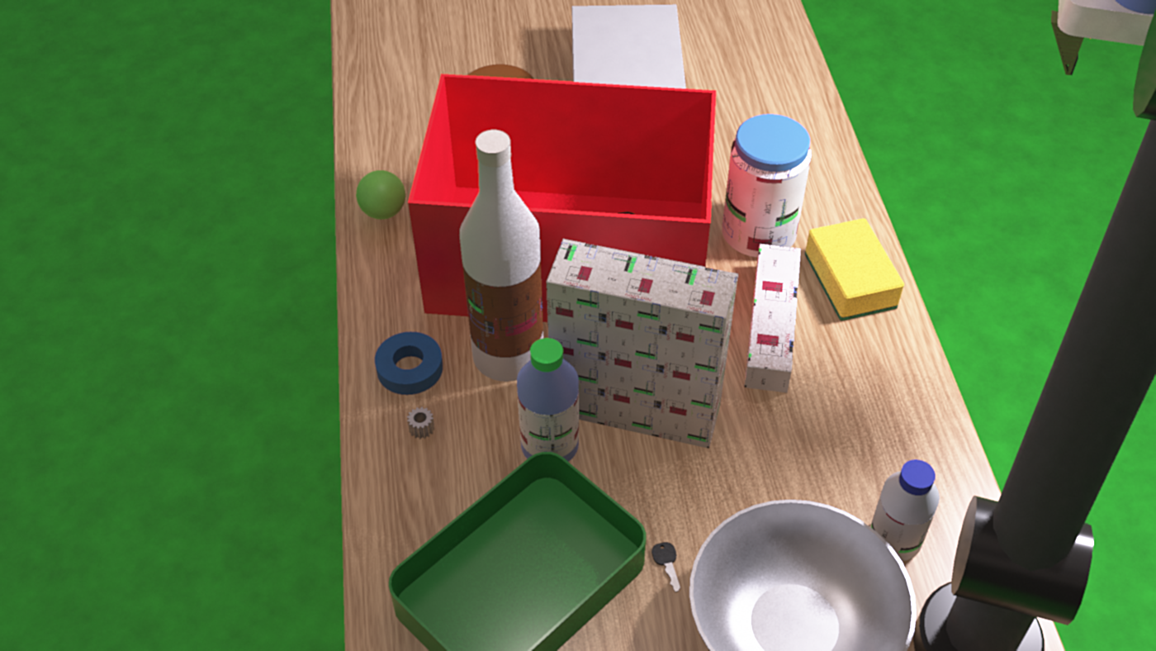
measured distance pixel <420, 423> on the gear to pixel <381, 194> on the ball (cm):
31
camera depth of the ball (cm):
146
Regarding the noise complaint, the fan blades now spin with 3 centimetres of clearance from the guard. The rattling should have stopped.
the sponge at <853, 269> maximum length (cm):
11
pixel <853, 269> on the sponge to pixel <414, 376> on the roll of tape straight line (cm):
48
